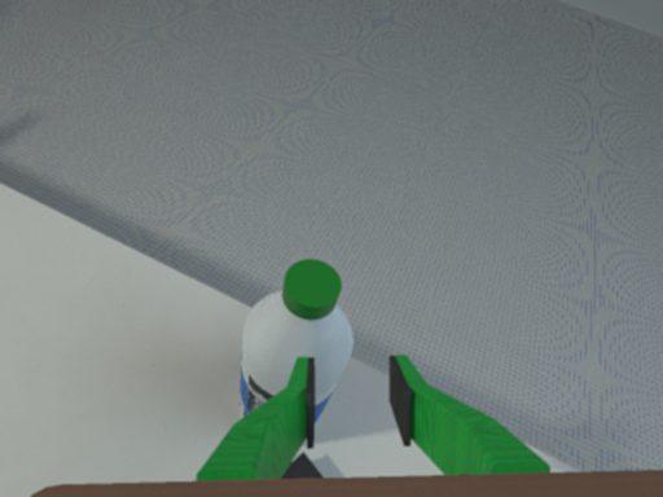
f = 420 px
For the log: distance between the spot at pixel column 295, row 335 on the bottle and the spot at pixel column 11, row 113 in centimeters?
180.6
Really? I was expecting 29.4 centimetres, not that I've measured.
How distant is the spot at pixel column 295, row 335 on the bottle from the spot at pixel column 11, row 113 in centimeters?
180.6
